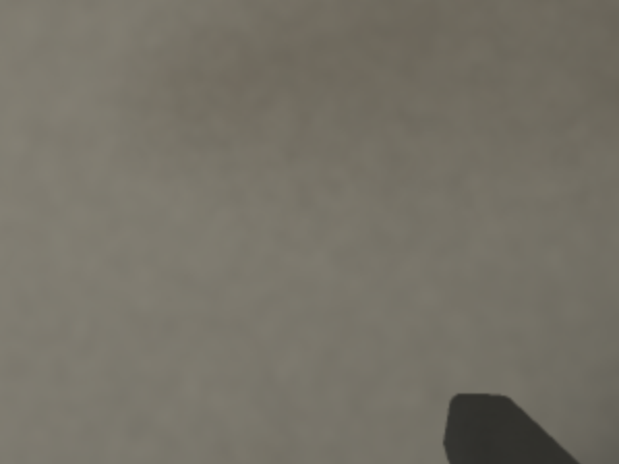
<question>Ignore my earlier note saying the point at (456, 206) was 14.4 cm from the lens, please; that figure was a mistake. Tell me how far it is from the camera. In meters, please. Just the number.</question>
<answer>0.189</answer>
